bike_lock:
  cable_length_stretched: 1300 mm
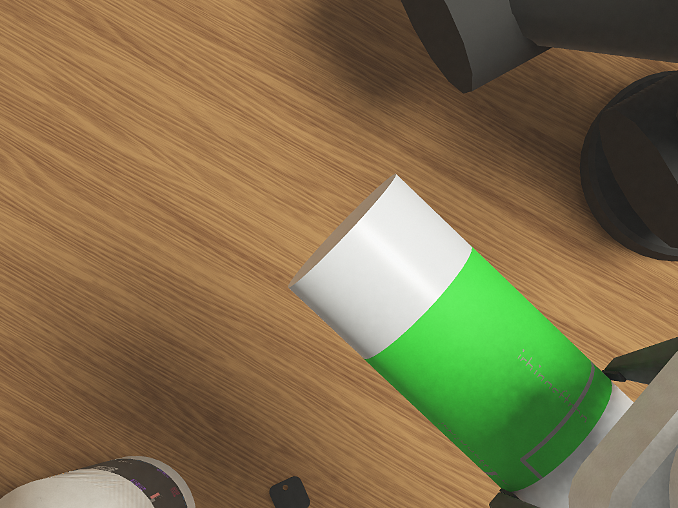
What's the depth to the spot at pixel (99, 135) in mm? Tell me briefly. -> Roughly 840 millimetres.
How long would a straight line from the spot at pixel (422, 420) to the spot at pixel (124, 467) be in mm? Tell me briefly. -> 223 millimetres or so.
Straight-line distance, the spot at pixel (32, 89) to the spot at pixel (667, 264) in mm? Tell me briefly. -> 482 millimetres
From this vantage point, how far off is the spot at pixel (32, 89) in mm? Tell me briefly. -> Roughly 844 millimetres from the viewpoint.
